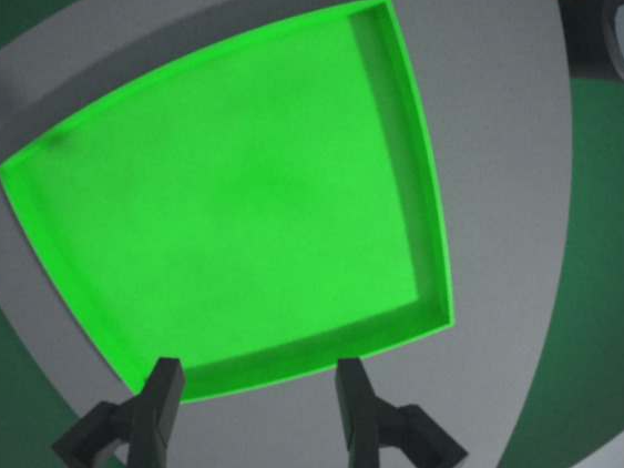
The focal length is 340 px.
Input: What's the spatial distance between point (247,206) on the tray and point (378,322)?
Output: 0.135 m
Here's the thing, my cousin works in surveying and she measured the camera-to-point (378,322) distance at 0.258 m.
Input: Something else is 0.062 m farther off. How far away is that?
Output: 0.32 m
